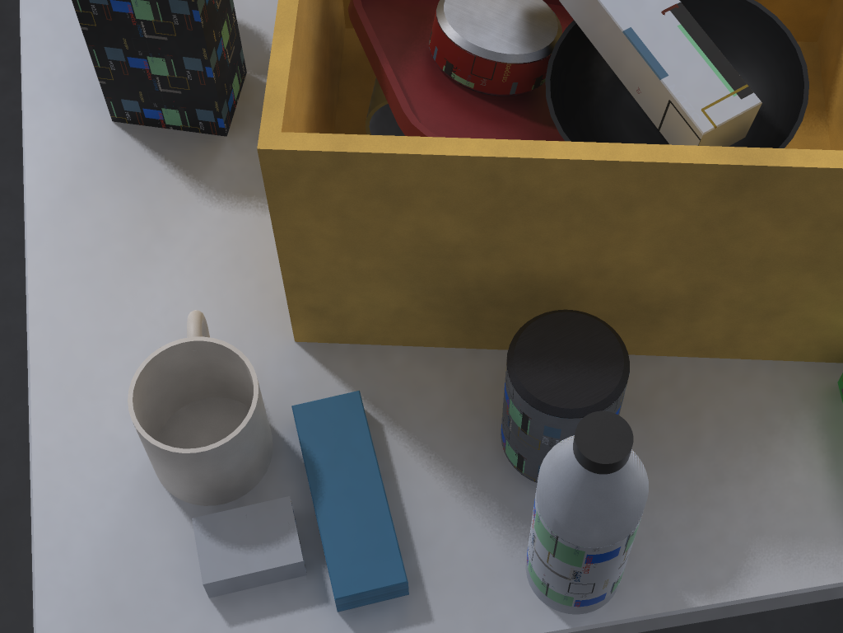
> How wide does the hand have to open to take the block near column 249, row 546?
around 0.063 m
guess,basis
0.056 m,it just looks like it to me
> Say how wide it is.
around 0.063 m
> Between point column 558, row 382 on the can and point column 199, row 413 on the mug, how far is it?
around 0.258 m
